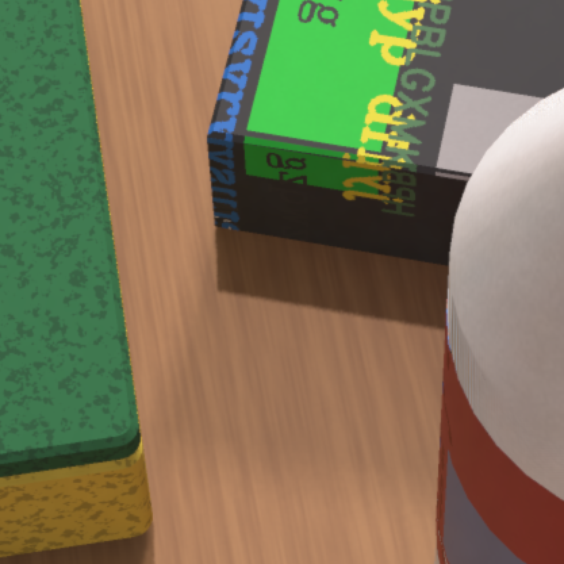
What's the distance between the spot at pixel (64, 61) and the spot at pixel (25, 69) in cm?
0.6cm.
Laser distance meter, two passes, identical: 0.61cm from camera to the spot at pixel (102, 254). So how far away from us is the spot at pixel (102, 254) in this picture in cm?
0.61cm can't be right. It looks like about 39.3cm.
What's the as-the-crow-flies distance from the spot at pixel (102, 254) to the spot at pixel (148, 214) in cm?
4.1cm.
